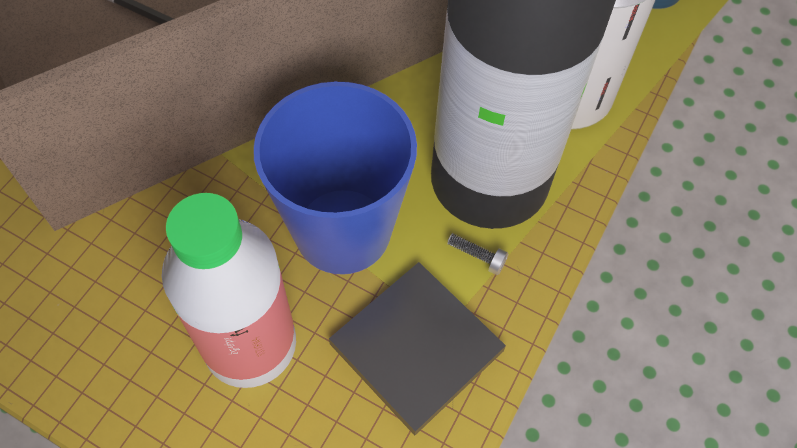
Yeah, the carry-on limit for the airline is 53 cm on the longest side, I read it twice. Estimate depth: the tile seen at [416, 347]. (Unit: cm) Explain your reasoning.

True size ≈ 7.1 cm
Edges: (371, 388), (461, 302)
Size in pixels = √((461 − 371)² + (388 − 302)²) = 124 px
Focal length ≈ 810 px
Depth = focal length × true size ÷ size in pixels = 810 × 7.1 ÷ 124 = 46.4 cm
